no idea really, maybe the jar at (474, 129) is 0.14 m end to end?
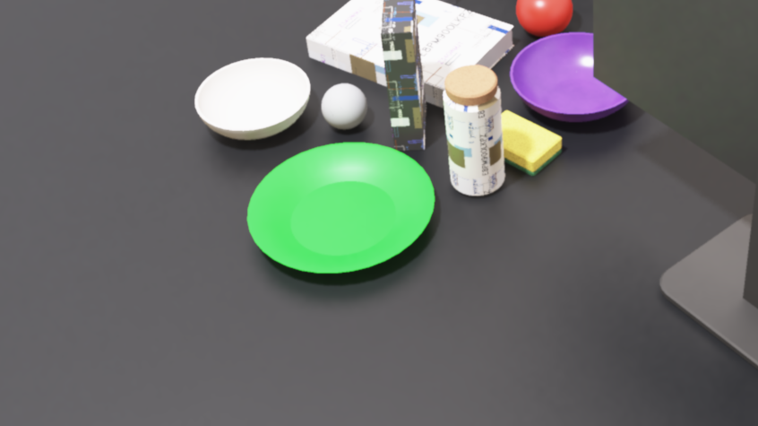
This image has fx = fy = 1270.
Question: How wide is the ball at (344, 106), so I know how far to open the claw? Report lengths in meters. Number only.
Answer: 0.05

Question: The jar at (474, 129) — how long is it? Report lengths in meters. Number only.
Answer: 0.16

